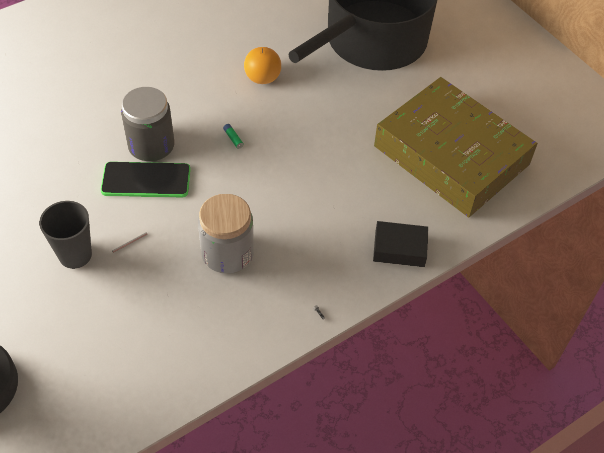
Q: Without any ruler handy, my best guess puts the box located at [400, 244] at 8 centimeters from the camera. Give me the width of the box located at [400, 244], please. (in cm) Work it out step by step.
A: Depth ≈ 138.4 cm
Edge pixels: (374, 241), (426, 246)
Size in the image = √((426 − 374)² + (246 − 241)²) = 52 px
Focal length ≈ 890 px
True size = depth × size in the image / focal length = 138.4 × 52 / 890 = 8.1 cm
